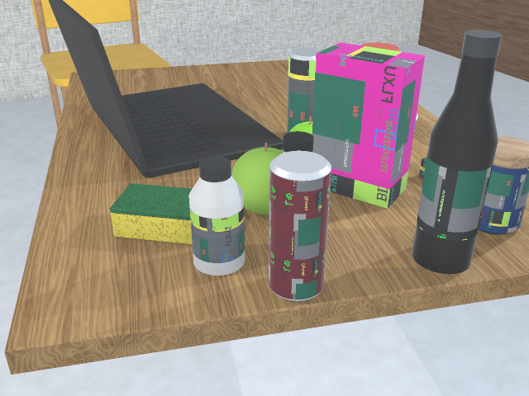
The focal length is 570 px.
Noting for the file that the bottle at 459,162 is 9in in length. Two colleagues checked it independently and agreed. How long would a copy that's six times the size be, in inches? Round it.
54in.
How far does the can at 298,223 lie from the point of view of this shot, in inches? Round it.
Around 19in.
